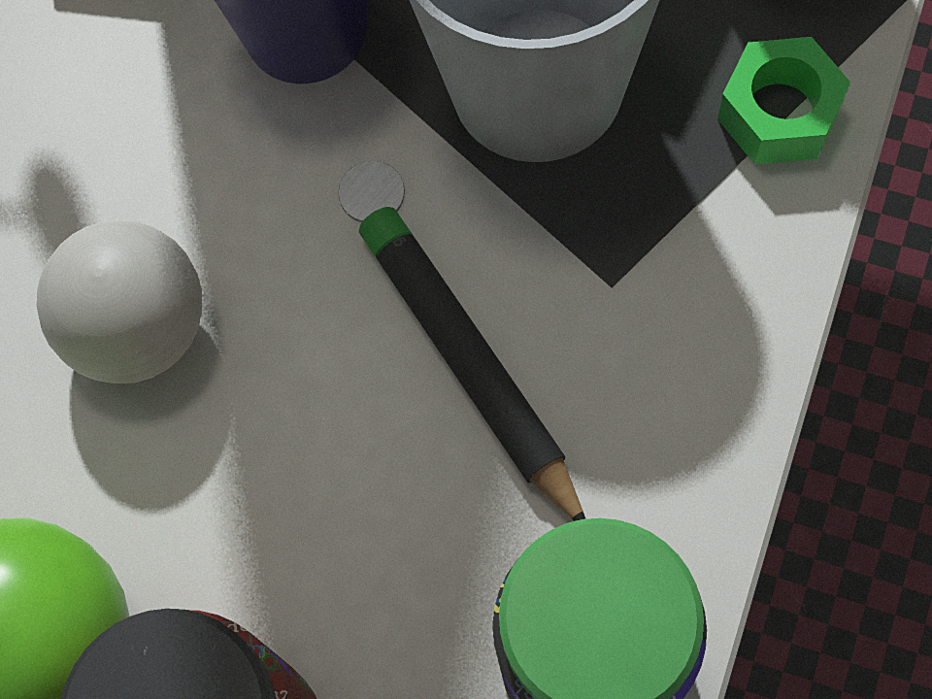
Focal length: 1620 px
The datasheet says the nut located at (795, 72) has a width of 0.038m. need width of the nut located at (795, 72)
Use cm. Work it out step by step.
Real span ≈ 3.8 cm (from the question)
There's nothing to calculate: the width is 3.8 cm.
